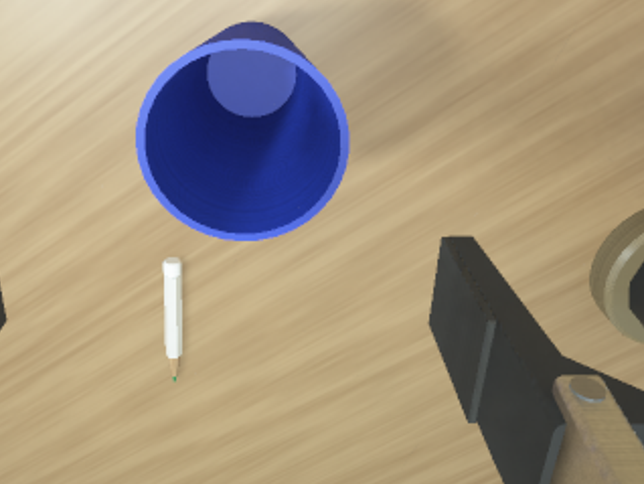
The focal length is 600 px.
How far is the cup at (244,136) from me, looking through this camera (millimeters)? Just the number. 286
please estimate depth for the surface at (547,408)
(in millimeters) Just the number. 90
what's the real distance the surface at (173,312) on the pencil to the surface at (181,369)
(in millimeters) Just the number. 52
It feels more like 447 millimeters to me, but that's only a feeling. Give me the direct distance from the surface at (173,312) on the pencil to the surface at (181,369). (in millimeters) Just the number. 52
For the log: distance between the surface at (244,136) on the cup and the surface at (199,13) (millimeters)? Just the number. 66
